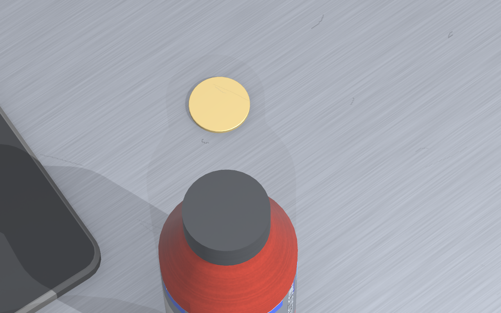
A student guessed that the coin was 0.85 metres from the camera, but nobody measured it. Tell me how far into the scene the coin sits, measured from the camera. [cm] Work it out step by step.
True size ≈ 2.5 cm
Edge pixels: (188, 104), (249, 104)
Apparent size = 249 − 188 = 61 px
Focal length ≈ 1870 px
Distance from the camera = focal length × true size / apparent size = 1870 × 2.5 / 61 = 76.6 cm
